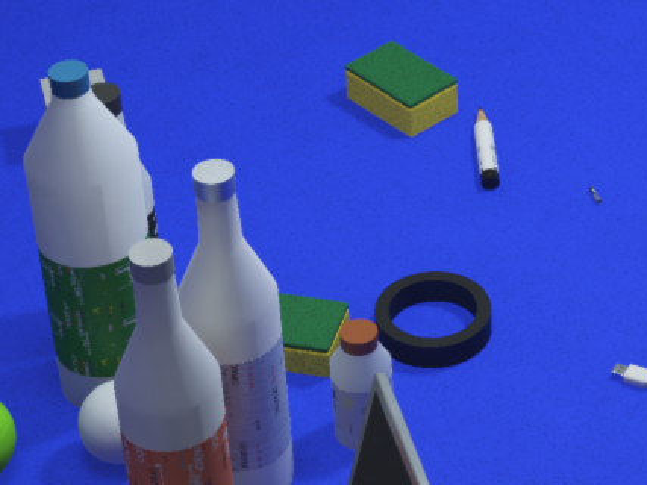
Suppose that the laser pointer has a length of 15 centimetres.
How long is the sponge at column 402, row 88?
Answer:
11 centimetres.
